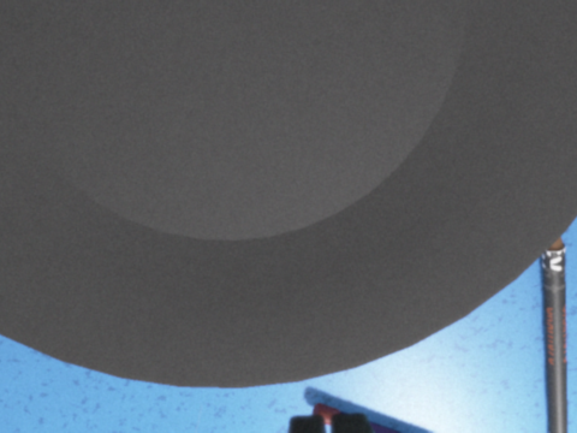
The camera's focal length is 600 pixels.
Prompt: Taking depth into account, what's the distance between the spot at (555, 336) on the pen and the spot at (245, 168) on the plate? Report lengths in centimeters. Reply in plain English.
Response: The spot at (555, 336) on the pen and the spot at (245, 168) on the plate are 14.7 cm apart.

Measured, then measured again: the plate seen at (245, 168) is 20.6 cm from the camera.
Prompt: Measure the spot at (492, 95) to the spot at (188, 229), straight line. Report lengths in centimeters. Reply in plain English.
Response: A straight line from the spot at (492, 95) to the spot at (188, 229) would be 11.3 cm long.

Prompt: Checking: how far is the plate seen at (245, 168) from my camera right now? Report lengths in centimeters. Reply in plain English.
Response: The plate seen at (245, 168) has a depth from the camera of 20.6 cm.

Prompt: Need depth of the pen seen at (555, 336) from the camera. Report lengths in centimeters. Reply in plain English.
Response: Seen from the camera, the pen seen at (555, 336) lies at a depth of 24.9 cm.

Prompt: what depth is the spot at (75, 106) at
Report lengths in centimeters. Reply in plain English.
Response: The spot at (75, 106) sits 19.1 cm from the camera.

